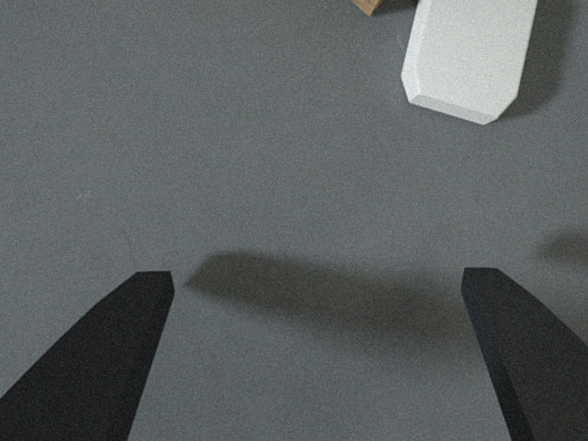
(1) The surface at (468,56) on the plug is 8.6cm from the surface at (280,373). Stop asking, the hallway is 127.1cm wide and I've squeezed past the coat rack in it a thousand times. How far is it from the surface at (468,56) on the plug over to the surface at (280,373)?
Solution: 8.6cm
